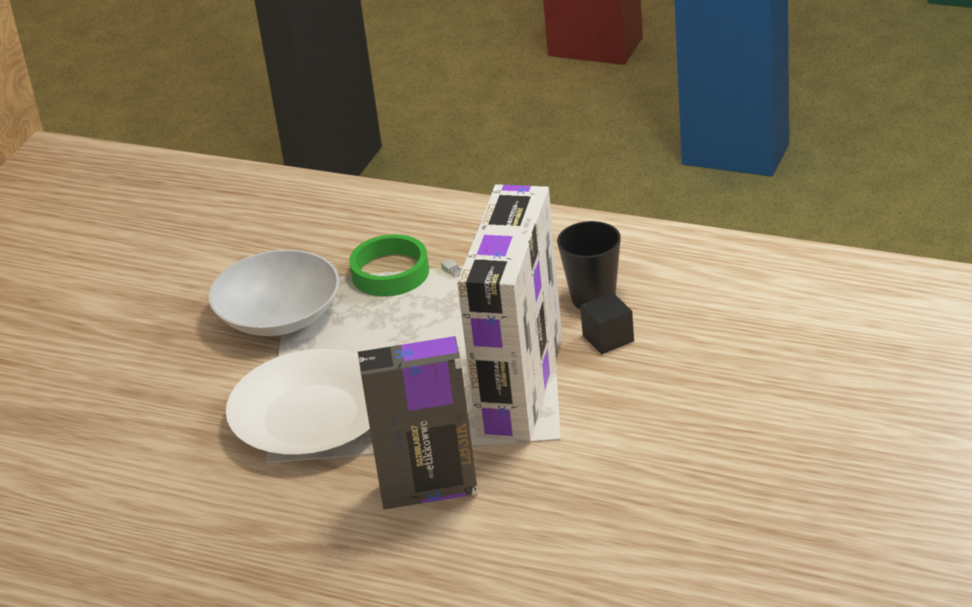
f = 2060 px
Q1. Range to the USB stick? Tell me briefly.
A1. 7.8 feet.

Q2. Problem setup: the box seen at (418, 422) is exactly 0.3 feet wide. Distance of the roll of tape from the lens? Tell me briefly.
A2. 7.3 feet.

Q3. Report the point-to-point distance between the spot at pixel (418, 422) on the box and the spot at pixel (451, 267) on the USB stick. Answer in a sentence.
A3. It comes to 1.3 feet.

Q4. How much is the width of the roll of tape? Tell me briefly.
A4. 0.3 feet

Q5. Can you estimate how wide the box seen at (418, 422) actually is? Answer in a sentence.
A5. That's given as 0.3 feet.

